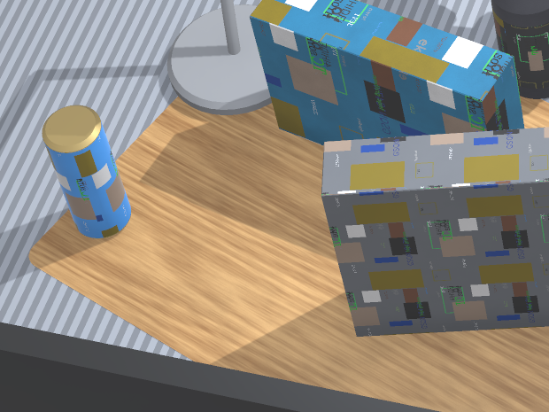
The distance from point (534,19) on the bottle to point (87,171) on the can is 0.41 m.
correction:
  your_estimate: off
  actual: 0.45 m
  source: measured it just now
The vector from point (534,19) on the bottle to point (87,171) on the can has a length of 0.45 m.
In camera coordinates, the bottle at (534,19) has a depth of 2.58 m.
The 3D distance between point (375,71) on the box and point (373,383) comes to 0.29 m.
